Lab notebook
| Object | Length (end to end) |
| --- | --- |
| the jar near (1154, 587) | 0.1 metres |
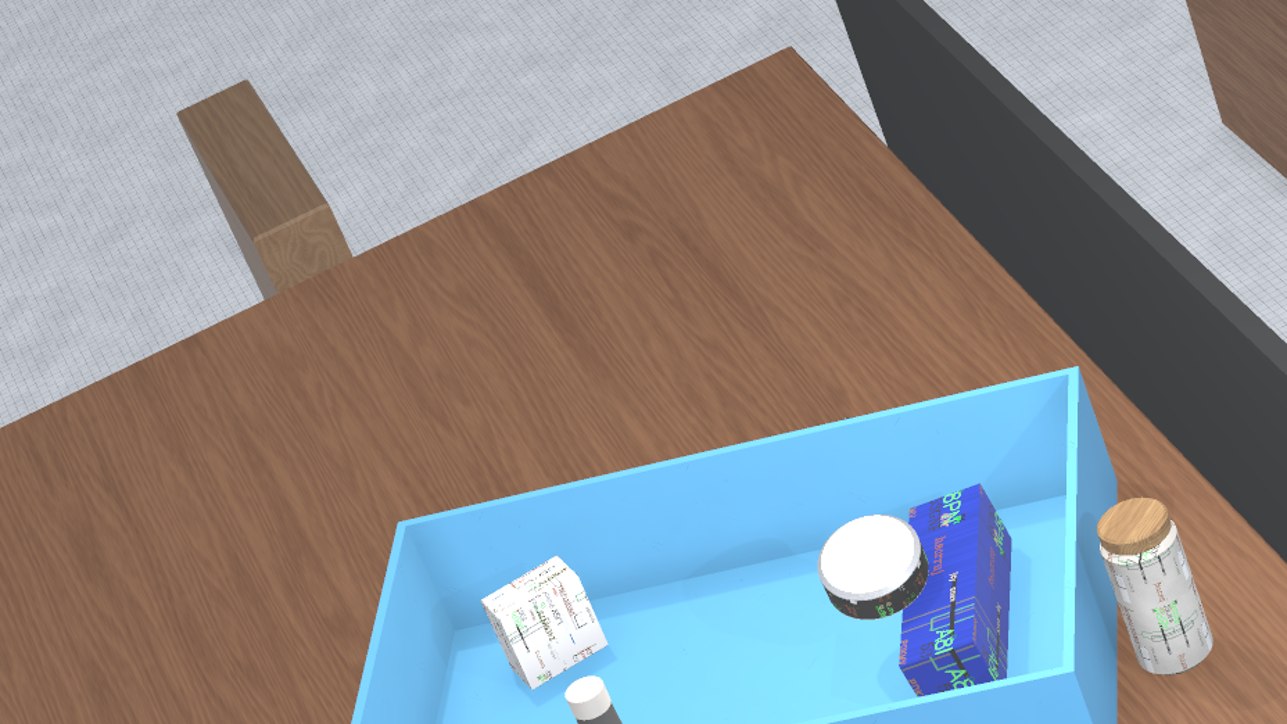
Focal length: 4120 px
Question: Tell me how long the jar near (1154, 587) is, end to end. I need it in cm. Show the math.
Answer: Actual size ≈ 10.0 cm (given)
Answer: 10.0 cm
